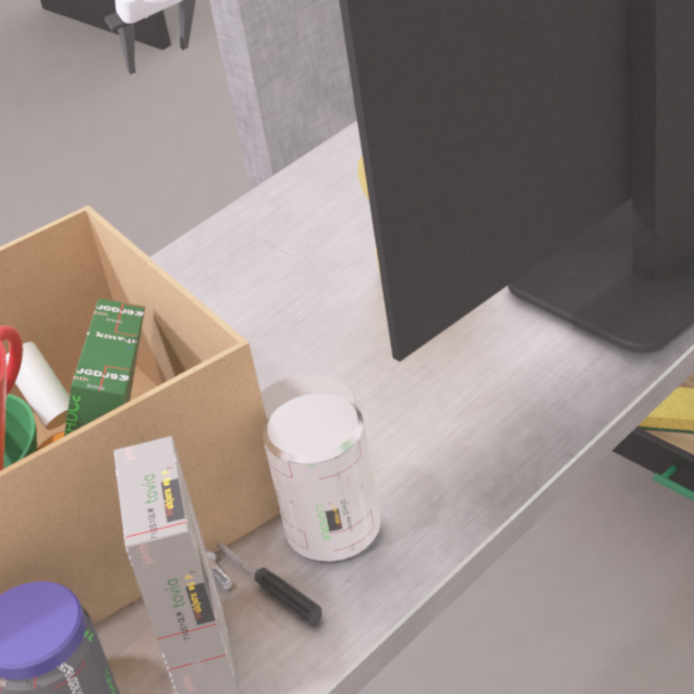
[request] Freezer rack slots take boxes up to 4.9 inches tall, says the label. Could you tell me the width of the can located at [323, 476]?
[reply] 2.9 inches
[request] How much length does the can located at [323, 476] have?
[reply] 5 inches
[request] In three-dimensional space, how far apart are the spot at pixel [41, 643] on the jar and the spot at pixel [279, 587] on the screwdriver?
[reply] 7.9 inches
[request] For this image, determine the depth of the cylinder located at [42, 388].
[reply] 42.7 inches
